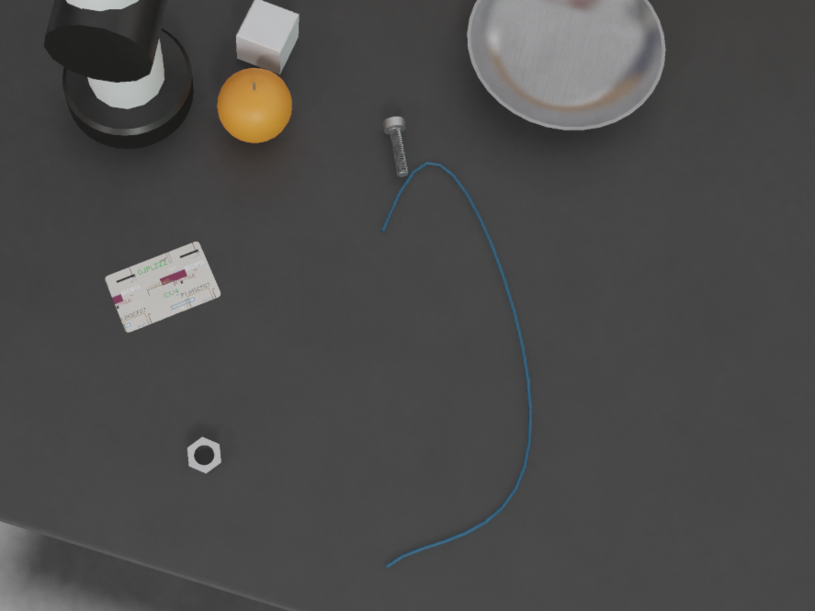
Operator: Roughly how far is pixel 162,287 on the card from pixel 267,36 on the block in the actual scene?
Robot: About 23.9 cm.
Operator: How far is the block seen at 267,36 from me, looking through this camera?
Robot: About 112.7 cm.
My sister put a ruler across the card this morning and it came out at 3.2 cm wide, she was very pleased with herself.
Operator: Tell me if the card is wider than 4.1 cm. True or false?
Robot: False.
